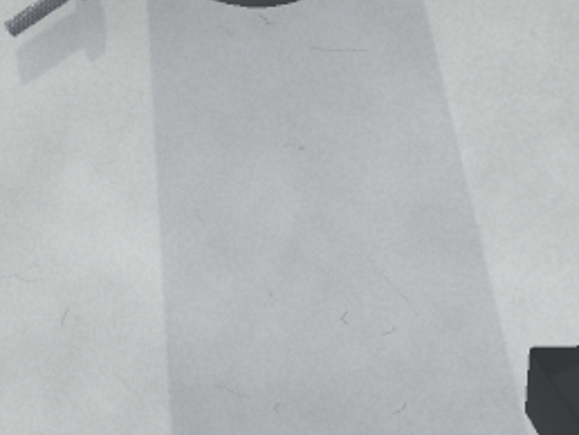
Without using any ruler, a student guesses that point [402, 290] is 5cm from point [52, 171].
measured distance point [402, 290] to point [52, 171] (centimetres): 7.9
